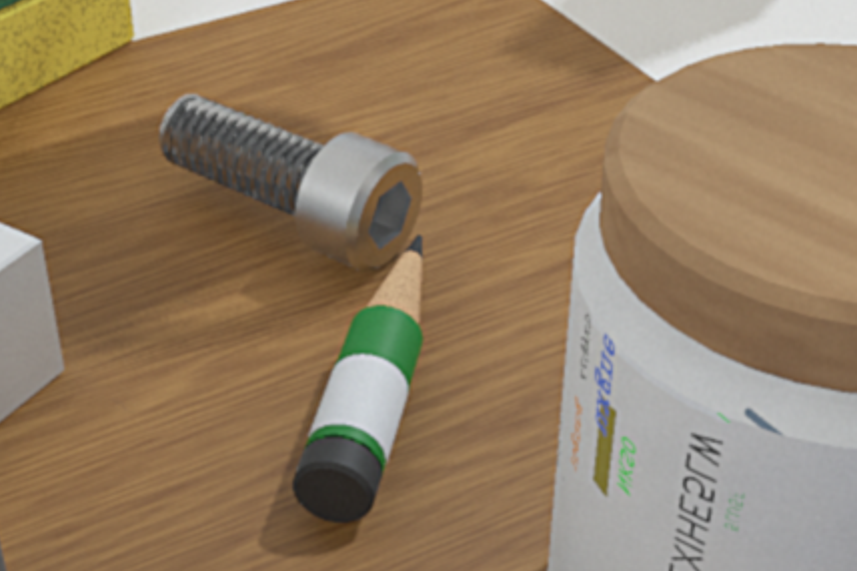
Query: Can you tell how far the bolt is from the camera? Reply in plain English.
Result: The z-distance from the camera to the bolt is 37.5 centimeters.
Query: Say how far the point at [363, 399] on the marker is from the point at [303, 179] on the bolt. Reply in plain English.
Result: From the point at [363, 399] on the marker to the point at [303, 179] on the bolt it is 7.9 centimeters.
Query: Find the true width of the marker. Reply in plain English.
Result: For the marker, the width is 1.6 centimeters.
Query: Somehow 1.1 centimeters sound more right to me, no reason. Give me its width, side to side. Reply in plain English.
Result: In reality, the marker is 1.6 centimeters wide.
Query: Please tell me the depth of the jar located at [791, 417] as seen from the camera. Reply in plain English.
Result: The distance between the lens and the jar located at [791, 417] is 20.3 centimeters.
